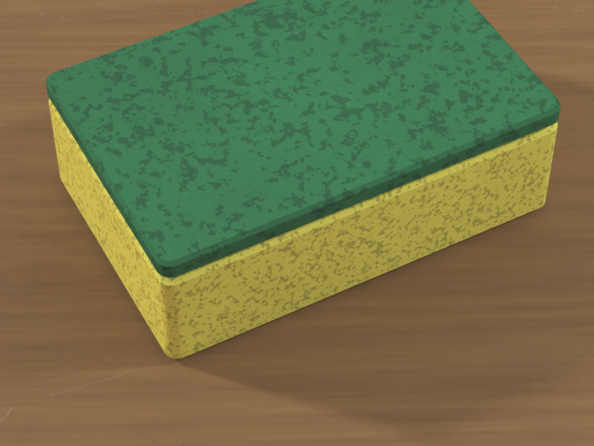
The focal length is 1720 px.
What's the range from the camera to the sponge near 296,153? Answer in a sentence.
The sponge near 296,153 sits 426 millimetres from the camera.
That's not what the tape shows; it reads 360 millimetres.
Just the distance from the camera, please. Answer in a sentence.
In camera coordinates, the sponge near 296,153 has a depth of 360 millimetres.
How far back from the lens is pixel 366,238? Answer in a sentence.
The range from the camera to pixel 366,238 is 367 millimetres.
